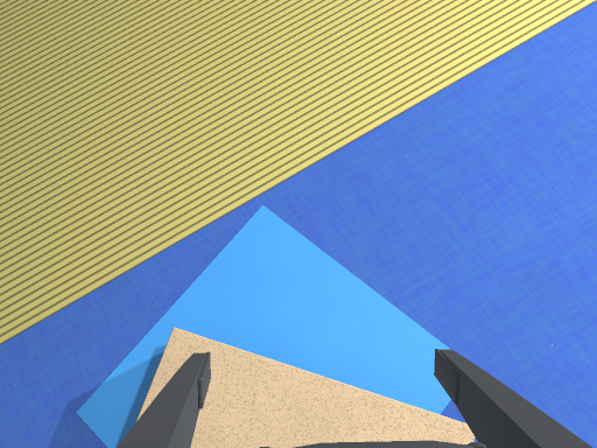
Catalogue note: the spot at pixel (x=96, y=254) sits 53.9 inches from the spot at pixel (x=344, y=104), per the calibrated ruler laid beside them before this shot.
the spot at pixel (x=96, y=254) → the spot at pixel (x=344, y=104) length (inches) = 53.9
